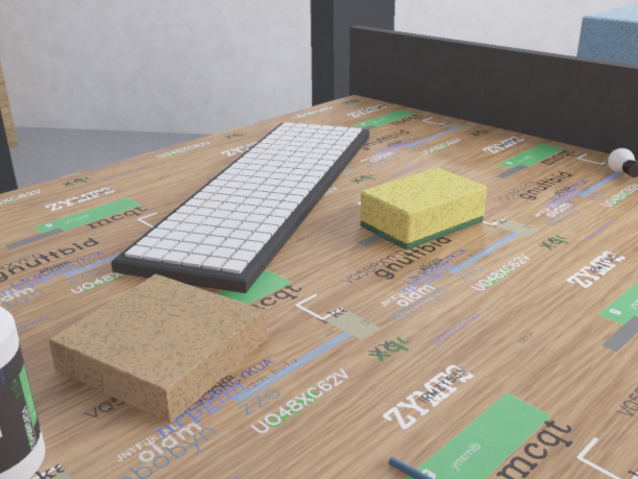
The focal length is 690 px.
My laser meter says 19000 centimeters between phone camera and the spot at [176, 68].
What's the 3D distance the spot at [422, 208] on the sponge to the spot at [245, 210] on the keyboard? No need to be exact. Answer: I get 18 centimeters.
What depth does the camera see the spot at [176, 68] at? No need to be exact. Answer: 19000 centimeters can't be right. It looks like about 366 centimeters.
